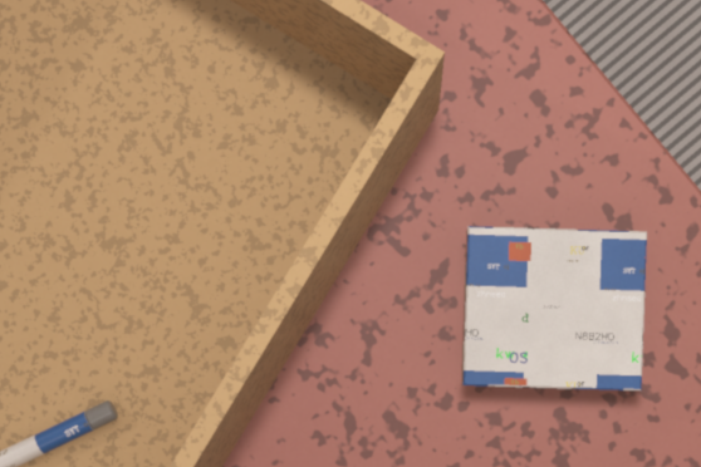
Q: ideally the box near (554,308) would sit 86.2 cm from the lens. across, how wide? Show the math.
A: Distance from the camera ≈ 66.5 cm
Edges: (463, 305), (643, 311)
Size in pixels = √((643 - 463)² + (311 - 305)²) = 180 px
Focal length ≈ 1400 px
Actual size = distance from the camera × size in pixels / focal length = 66.5 × 180 / 1400 = 8.6 cm
